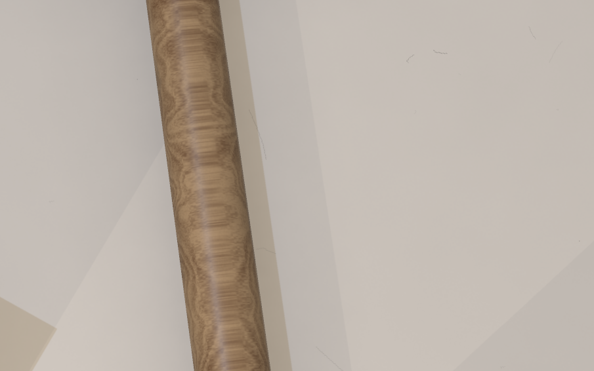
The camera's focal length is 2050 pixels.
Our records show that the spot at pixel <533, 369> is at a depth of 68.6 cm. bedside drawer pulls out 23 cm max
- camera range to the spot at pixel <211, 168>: 66.7 cm
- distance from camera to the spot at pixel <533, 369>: 68.6 cm
